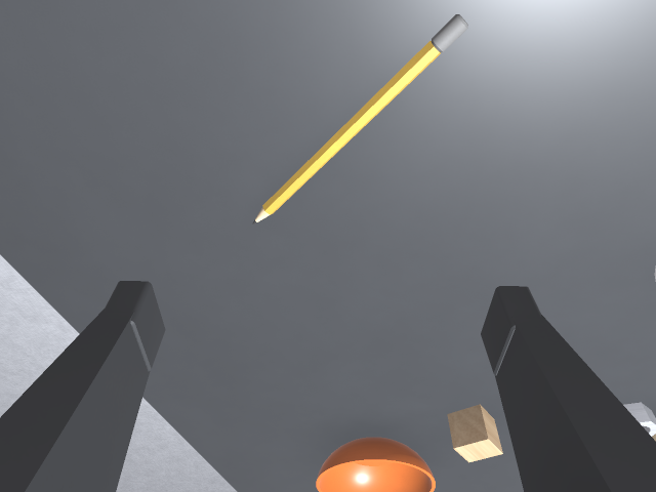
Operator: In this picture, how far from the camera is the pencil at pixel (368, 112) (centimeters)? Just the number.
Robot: 21.7
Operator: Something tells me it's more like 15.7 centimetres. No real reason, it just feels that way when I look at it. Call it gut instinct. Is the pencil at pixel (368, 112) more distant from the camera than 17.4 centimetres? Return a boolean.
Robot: True
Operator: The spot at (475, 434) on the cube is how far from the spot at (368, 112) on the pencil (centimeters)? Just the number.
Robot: 29
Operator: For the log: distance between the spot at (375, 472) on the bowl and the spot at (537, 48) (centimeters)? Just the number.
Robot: 41.6
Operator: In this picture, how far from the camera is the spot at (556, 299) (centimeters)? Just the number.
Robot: 30.7
